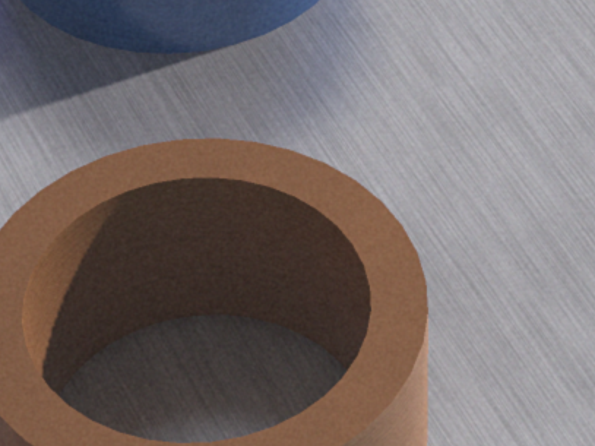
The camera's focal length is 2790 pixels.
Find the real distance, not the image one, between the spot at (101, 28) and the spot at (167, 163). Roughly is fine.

10 cm.

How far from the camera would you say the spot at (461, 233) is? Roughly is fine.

69 cm.

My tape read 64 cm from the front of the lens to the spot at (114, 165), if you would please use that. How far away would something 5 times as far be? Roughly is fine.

320 cm.

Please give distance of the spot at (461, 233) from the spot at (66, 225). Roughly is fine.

11 cm.

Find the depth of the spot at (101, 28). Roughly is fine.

73 cm.

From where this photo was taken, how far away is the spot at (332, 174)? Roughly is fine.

64 cm.

